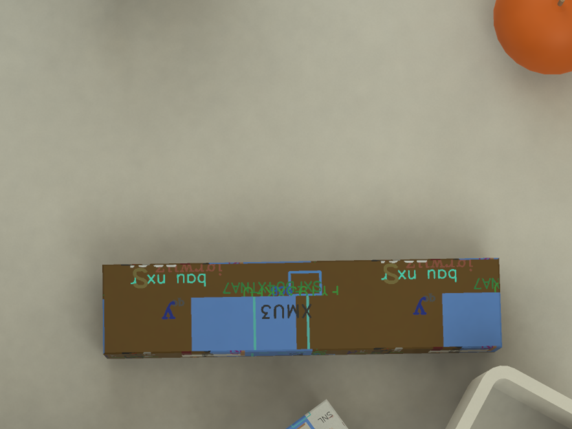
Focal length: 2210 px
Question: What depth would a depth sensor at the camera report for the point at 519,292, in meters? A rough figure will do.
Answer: 1.17

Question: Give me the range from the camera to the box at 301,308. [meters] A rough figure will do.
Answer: 1.13

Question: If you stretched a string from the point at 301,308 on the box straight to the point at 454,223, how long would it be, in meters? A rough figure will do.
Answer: 0.1

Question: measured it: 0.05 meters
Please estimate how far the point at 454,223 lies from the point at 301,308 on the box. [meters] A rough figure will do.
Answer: 0.05

